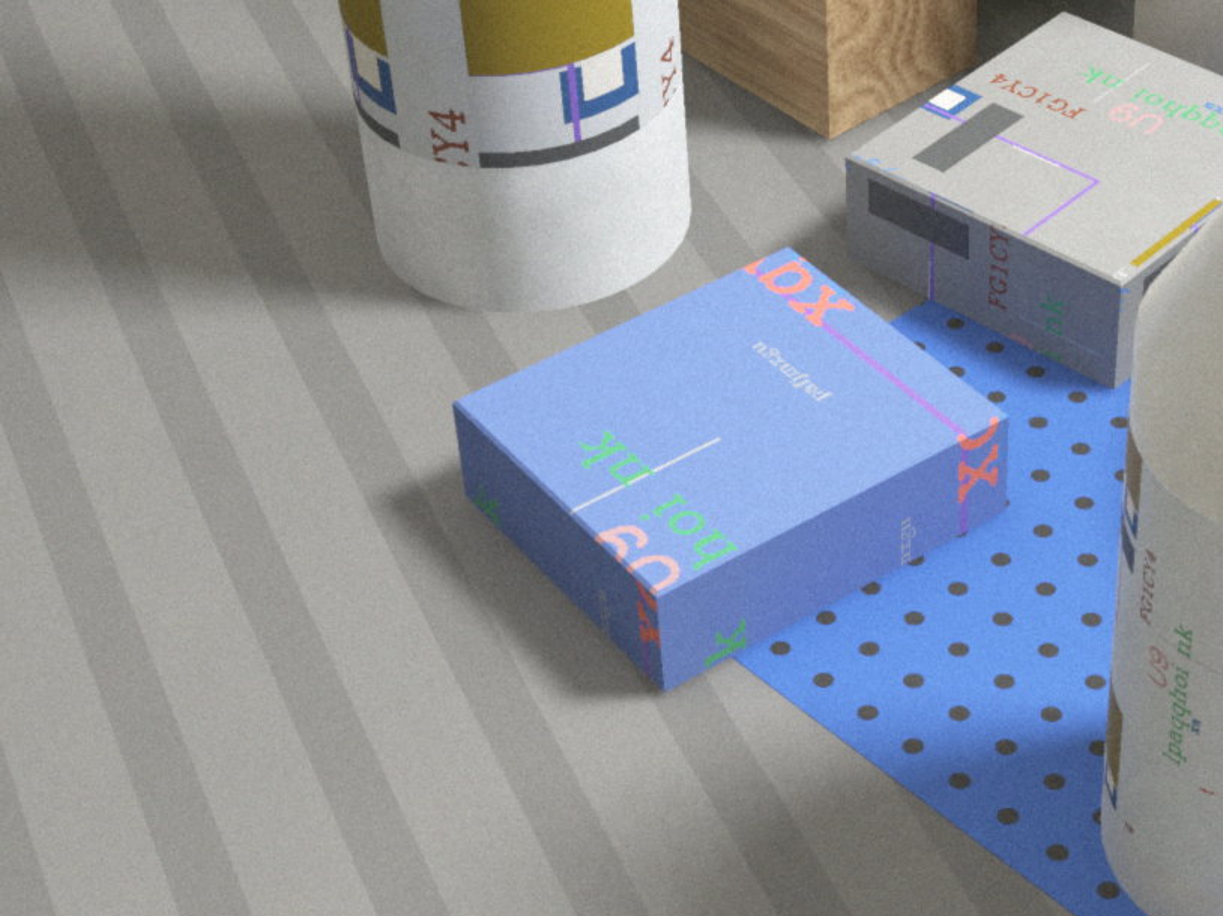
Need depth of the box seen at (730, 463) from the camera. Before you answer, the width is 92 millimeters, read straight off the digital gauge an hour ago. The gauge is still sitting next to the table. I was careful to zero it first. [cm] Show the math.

Real size ≈ 9.2 cm (as stated)
Opposite edges: (533, 561), (924, 352)
Size in the image = √((924 - 533)² + (561 - 352)²) = 443 px
Focal length ≈ 2690 px
Distance from the camera = focal length × real size / size in the image = 2690 × 9.2 / 443 = 55.9 cm
